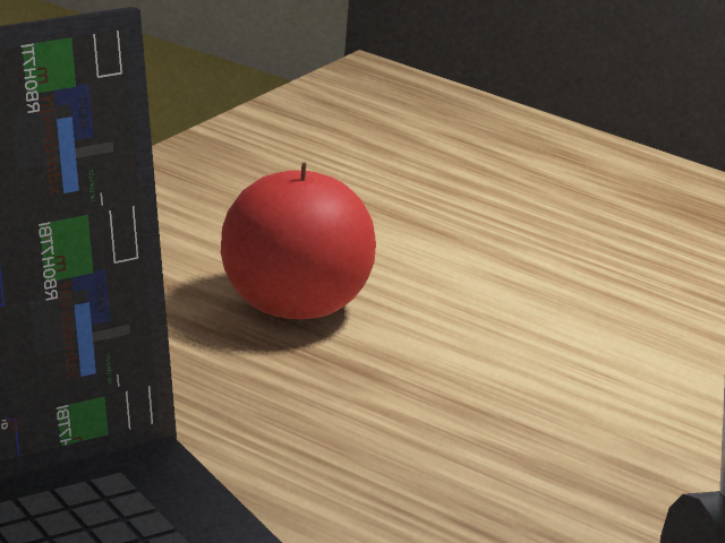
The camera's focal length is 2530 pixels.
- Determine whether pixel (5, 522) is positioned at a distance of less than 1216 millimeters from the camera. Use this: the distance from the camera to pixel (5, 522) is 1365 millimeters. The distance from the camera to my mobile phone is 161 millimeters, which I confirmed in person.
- no
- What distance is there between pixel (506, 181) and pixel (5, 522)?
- 599 millimeters
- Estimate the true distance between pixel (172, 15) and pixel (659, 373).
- 3012 millimeters
